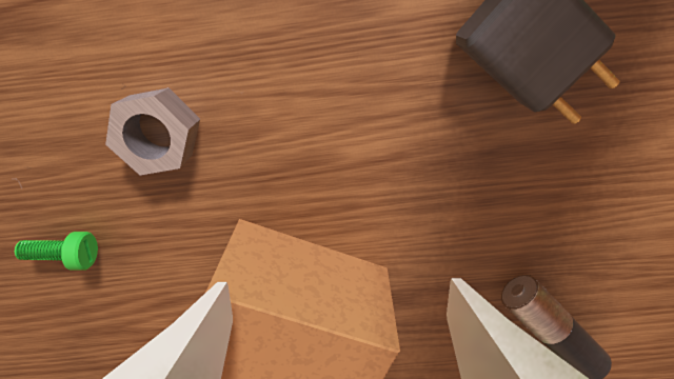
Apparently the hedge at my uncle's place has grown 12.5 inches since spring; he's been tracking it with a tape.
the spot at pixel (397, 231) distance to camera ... 8.6 inches
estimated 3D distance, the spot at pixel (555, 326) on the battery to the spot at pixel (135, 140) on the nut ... 8.7 inches
